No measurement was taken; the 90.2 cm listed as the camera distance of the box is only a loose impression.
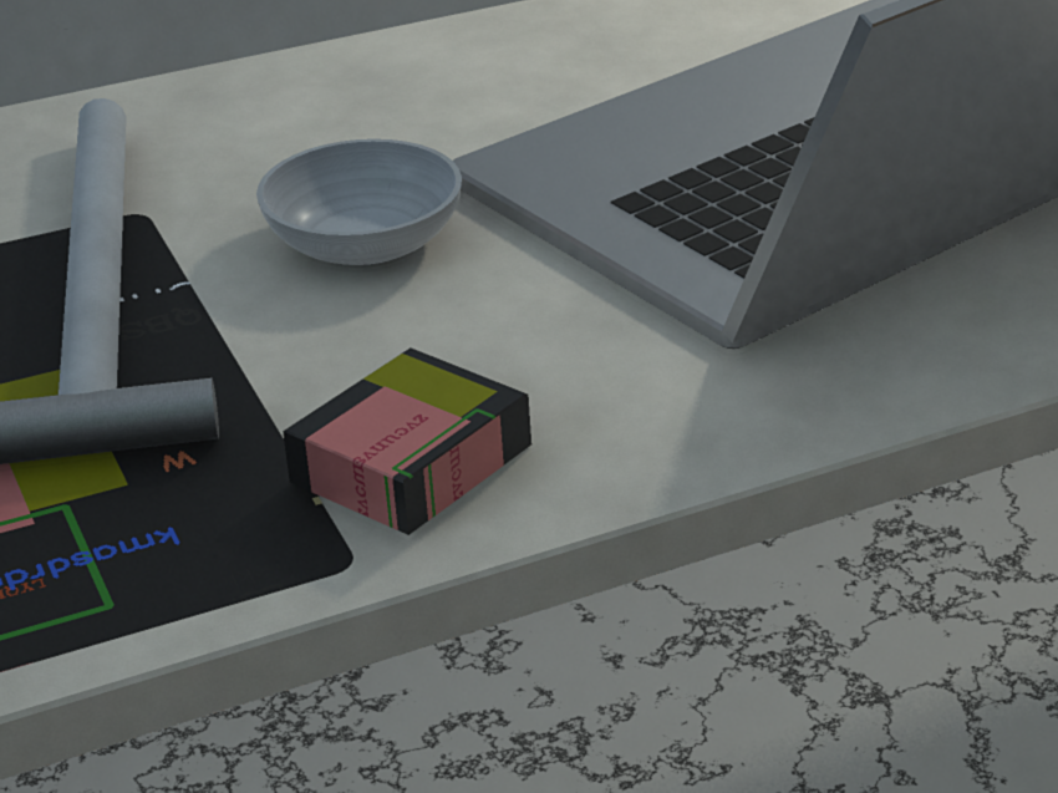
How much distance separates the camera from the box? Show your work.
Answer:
Actual span ≈ 8.9 cm
Edge pixels: (324, 497), (498, 383)
Apparent span = √((498 - 324)² + (497 - 383)²) = 208 px
Focal length ≈ 2410 px
Distance from the camera = focal length · actual span / apparent span = 2410 · 8.9 / 208 = 103.1 cm
